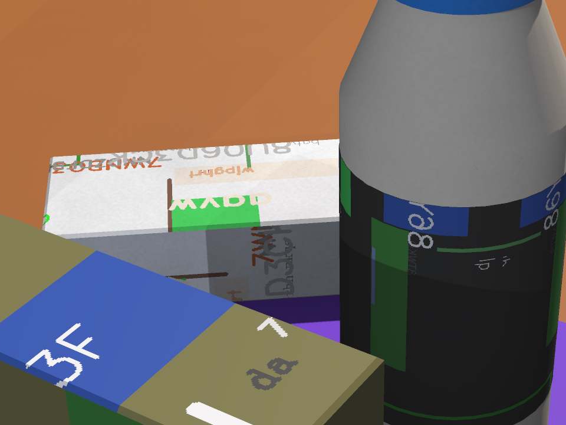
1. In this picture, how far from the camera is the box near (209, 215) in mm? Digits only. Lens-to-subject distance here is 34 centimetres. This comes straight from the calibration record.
340
